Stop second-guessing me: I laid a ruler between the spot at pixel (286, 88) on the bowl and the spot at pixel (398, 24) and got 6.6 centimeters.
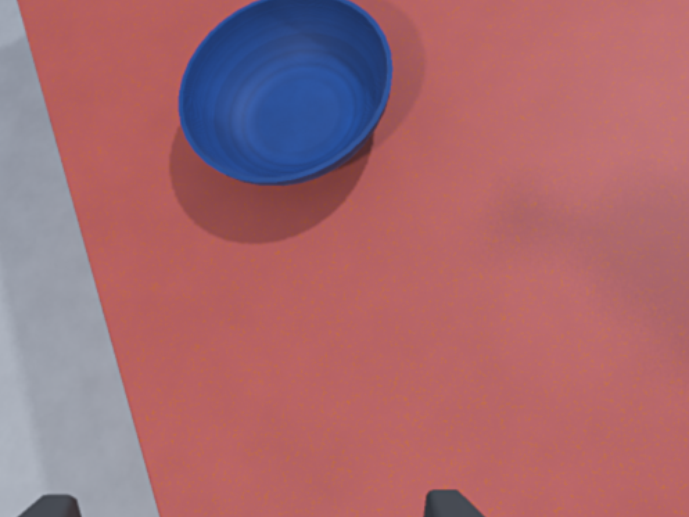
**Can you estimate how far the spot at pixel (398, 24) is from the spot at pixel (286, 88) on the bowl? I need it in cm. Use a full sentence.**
The direct distance between the spot at pixel (286, 88) on the bowl and the spot at pixel (398, 24) works out to 6.6 centimetres.

